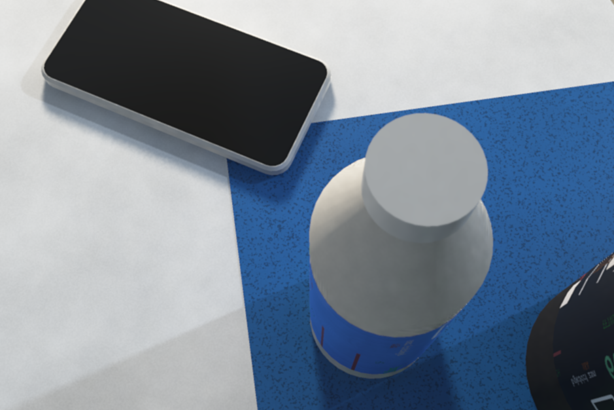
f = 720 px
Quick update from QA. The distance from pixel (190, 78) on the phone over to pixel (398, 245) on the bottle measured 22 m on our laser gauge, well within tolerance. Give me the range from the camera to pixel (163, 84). ~37.2 centimetres
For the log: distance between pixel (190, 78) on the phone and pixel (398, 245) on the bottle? I think there's been a mix-up: it looks like 21.5 centimetres, not 22 m.
